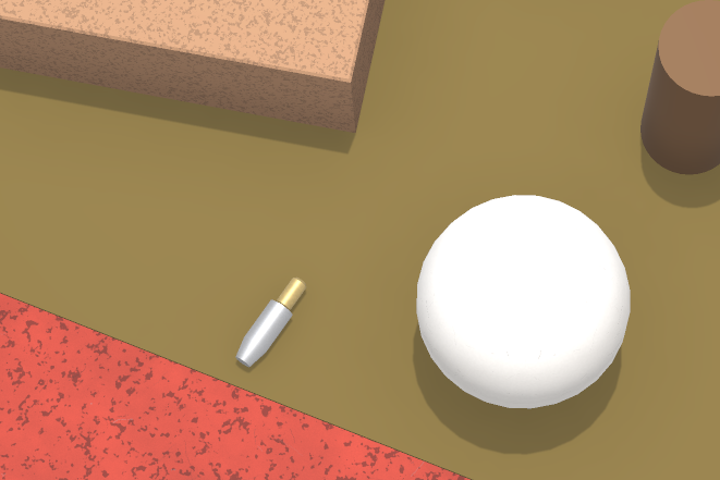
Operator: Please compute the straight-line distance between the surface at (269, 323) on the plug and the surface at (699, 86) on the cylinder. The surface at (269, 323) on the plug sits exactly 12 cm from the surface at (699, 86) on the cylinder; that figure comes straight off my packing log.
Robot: 12 cm
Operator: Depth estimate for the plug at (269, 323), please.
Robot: 59.7 cm
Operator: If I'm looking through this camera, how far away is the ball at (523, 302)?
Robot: 55.2 cm
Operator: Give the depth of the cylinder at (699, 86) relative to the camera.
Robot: 56.2 cm
